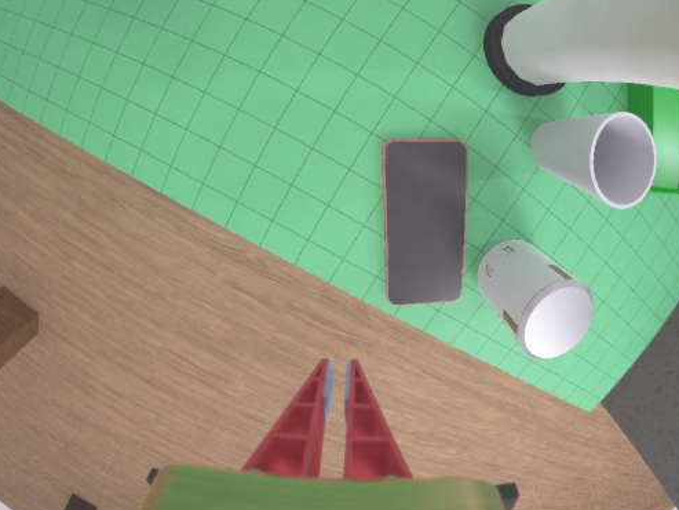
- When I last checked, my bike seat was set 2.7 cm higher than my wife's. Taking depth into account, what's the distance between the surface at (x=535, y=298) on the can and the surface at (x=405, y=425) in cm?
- 114.4 cm.
